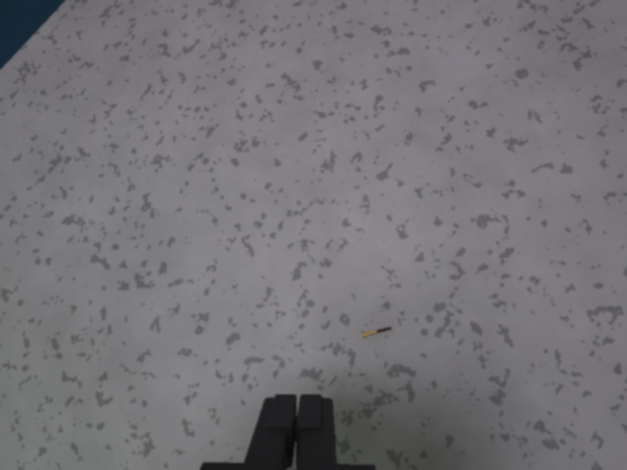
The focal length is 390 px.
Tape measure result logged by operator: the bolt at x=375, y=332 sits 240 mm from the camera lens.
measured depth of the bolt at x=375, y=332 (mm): 240
